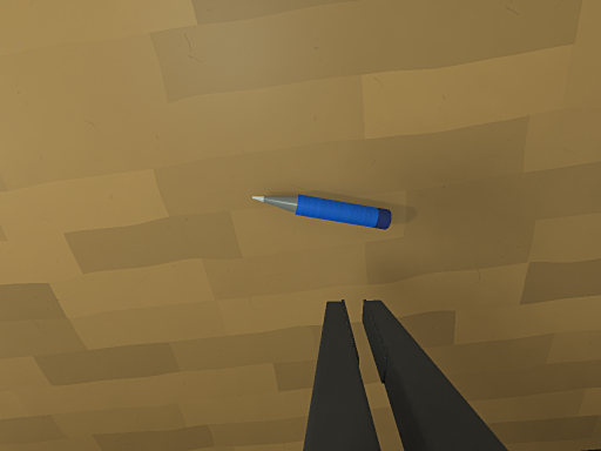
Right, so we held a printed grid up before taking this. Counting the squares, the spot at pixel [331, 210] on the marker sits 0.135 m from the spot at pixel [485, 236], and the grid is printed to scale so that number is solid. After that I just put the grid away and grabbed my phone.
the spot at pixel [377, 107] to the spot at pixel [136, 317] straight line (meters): 0.277
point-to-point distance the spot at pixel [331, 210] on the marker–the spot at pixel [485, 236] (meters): 0.135
